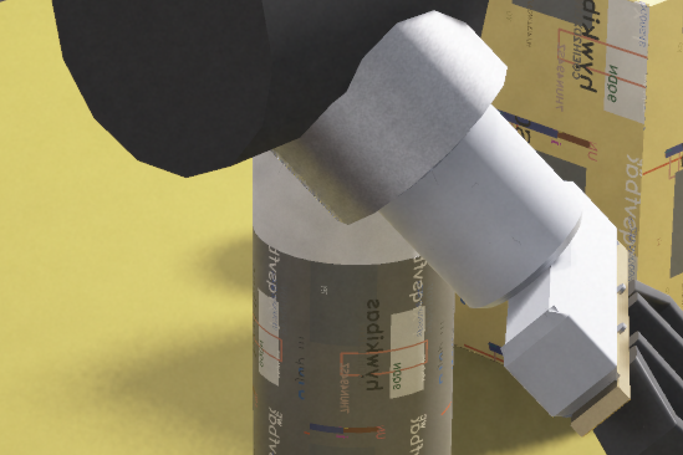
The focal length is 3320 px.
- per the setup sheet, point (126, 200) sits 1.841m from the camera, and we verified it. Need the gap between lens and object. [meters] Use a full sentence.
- The depth of point (126, 200) is 1.841m.
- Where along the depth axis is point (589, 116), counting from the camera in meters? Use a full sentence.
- The distance from the camera to point (589, 116) is 1.566m.
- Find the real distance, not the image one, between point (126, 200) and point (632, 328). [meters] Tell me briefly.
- Straight-line distance, point (126, 200) to point (632, 328): 0.78m.
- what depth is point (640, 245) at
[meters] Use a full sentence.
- Point (640, 245) sits 1.569m from the camera.
